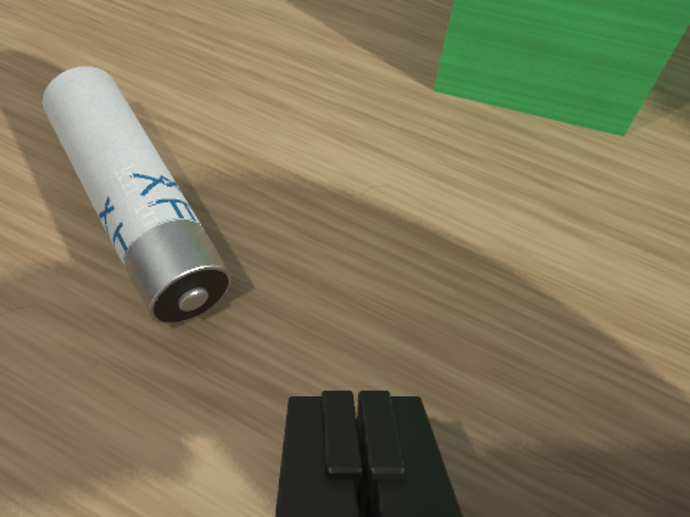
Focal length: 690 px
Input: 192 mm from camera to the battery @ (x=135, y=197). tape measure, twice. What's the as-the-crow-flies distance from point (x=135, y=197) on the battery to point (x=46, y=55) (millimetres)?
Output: 102 mm
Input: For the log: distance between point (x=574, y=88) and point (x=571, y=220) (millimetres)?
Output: 47 mm
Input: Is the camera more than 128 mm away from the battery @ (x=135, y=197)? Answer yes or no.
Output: yes
